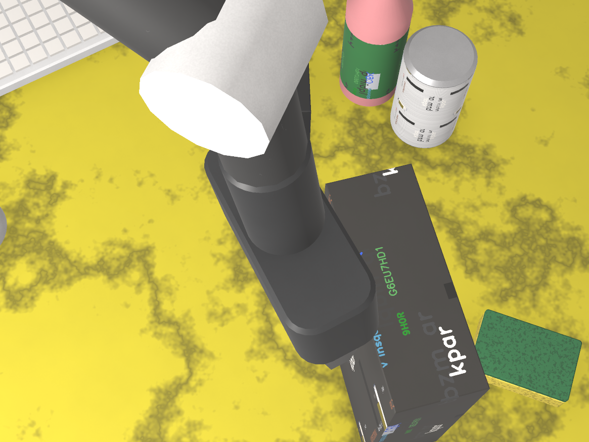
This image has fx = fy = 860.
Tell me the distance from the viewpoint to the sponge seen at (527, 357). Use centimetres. 74.6
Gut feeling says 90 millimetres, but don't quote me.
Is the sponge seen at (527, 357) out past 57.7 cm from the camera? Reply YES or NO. YES
